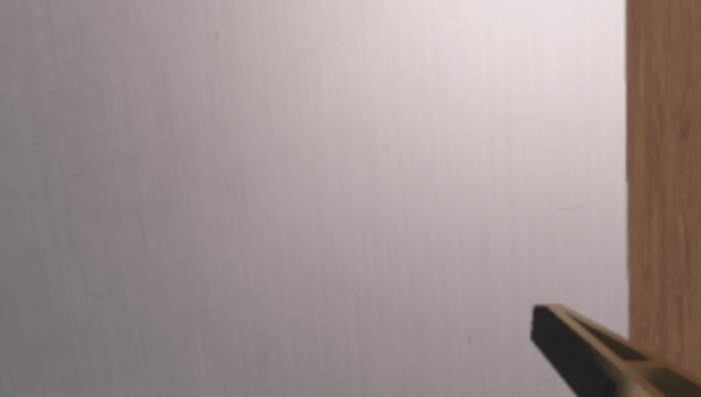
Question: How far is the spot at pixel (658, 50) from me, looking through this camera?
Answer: About 123.4 cm.

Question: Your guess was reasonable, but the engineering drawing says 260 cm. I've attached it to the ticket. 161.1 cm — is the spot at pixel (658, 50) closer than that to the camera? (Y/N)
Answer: N

